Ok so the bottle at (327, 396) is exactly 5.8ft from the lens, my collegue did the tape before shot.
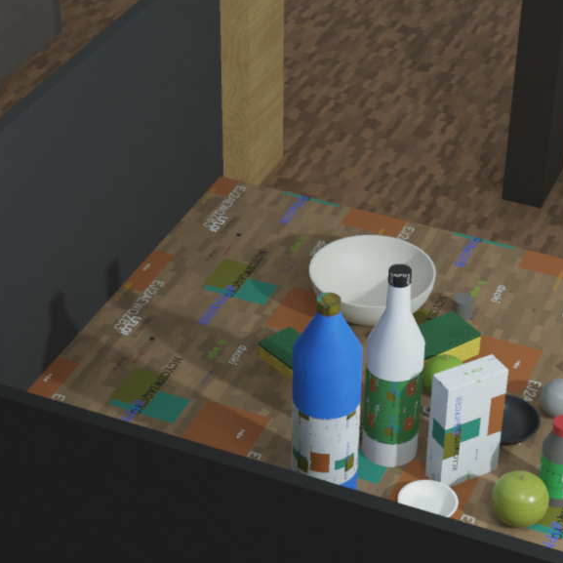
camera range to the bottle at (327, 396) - 5.8ft
